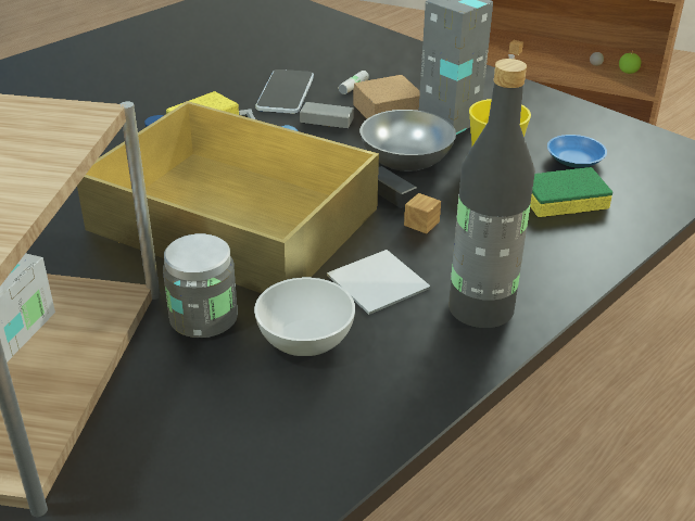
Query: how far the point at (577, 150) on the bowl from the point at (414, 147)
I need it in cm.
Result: 24.1
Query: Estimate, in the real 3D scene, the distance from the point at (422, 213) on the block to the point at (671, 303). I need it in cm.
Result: 130.8
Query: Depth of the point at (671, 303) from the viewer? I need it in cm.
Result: 227
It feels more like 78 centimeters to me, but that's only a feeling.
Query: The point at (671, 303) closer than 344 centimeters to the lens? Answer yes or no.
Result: yes
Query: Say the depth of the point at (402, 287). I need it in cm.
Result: 109.6
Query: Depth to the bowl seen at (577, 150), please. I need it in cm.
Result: 136.7
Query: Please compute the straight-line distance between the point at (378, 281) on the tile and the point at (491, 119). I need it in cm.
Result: 26.7
